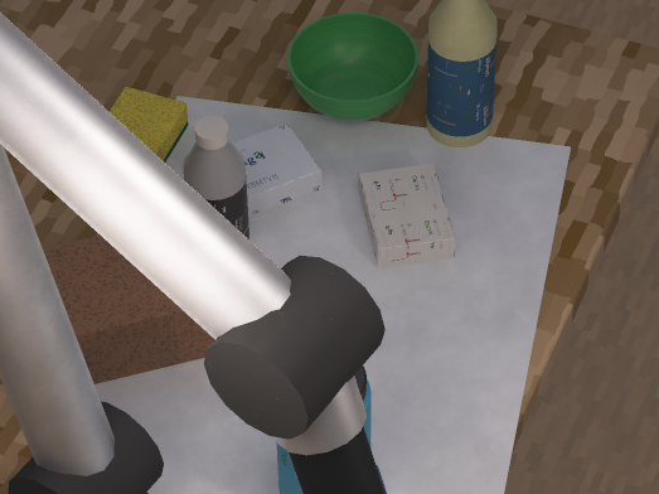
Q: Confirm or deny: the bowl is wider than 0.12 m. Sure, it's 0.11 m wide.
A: no
